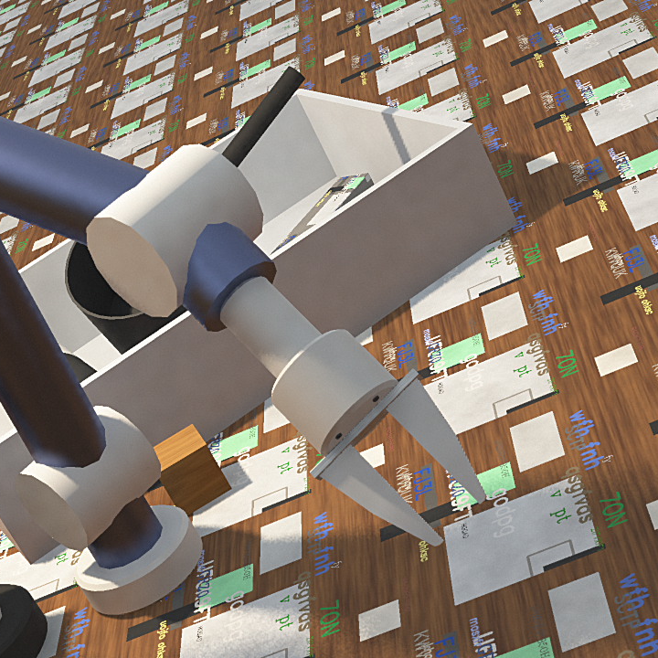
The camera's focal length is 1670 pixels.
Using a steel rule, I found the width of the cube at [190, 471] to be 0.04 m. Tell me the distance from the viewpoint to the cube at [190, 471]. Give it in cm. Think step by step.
Real size = 4.0 cm (your figure)
Edge pixels: (163, 485), (212, 456)
Apparent size = √((212 - 163)² + (485 - 456)²) = 57 px
Distance = focal length · real size / apparent size = 1670 · 4.0 / 57 = 117.2 cm
